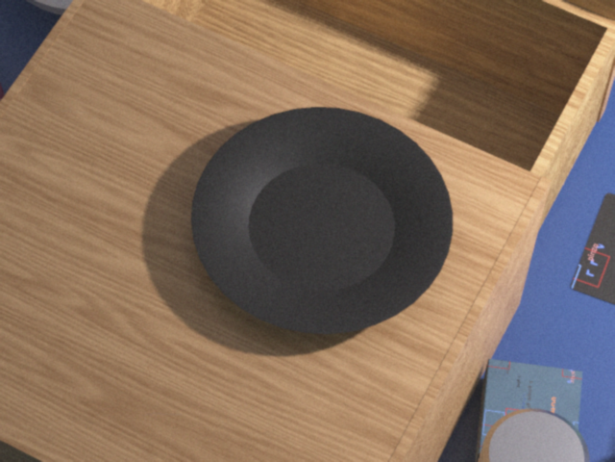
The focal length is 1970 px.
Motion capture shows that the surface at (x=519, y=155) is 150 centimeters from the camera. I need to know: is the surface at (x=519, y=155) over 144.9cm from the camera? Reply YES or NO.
YES

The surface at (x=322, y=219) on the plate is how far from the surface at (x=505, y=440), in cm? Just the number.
18.3

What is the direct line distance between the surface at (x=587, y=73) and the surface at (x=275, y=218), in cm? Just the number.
26.7

